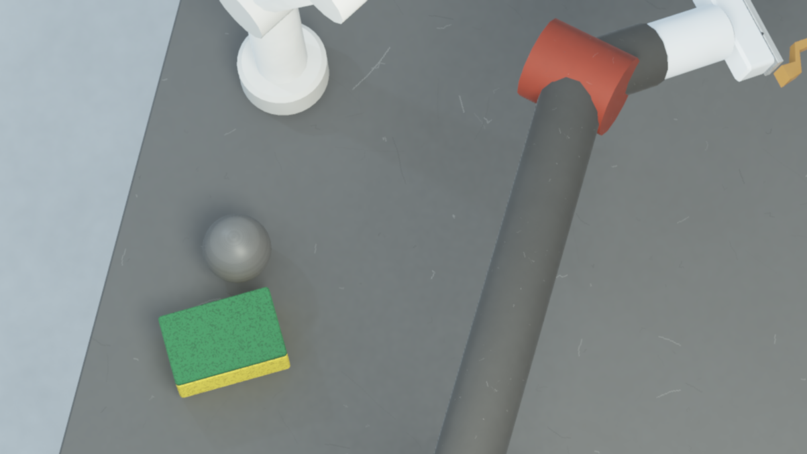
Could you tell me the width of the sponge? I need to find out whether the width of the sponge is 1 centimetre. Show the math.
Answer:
Depth ≈ 315.1 cm
Edges: (168, 357), (279, 327)
Size in the image = sqrt((279 - 168)^2 + (357 - 327)^2) = 115 px
Focal length ≈ 3880 px
Physical size = depth * size in the image / focal length = 315.1 * 115 / 3880 = 9.3 cm
